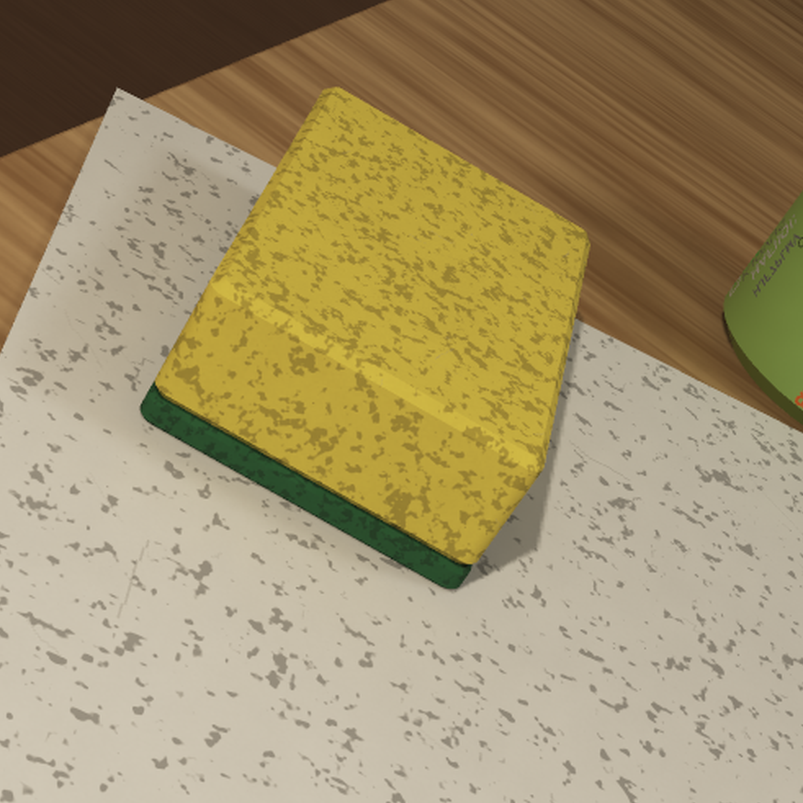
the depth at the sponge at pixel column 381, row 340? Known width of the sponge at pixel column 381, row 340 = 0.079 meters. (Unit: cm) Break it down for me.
Actual size = 7.9 cm (your figure)
Endpoints: (230, 247), (550, 430)
Size in pixels = sqrt((550 - 230)^2 + (430 - 247)^2) = 369 px
Focal length: about 1980 px
Depth = focal length * actual size / size in pixels = 1980 * 7.9 / 369 = 42.4 cm
